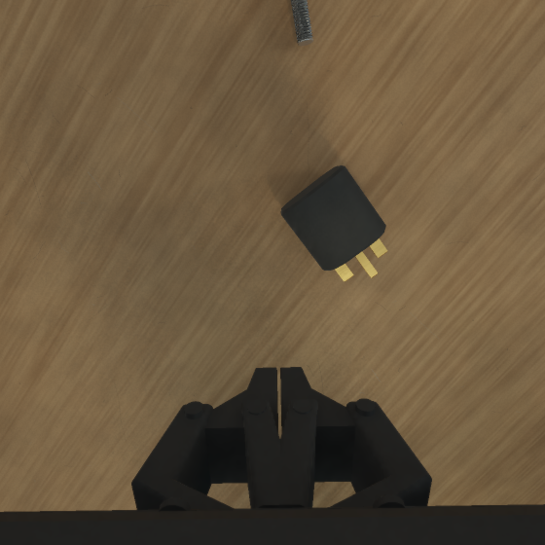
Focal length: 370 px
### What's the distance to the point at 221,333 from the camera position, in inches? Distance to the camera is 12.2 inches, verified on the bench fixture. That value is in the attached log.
12.2

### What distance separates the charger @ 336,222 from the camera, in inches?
9.1

